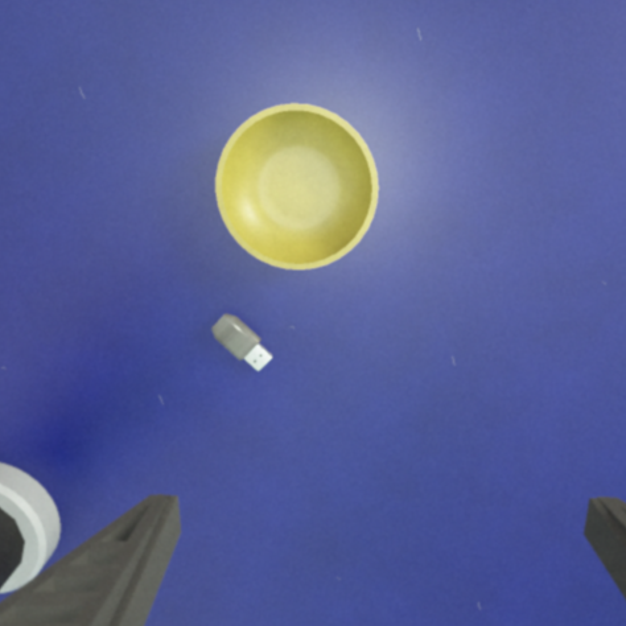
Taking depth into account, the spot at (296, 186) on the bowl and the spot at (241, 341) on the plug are 9.6 cm apart.
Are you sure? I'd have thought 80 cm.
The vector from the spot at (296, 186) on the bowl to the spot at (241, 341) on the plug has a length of 9.6 cm.
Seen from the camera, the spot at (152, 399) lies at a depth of 33.8 cm.
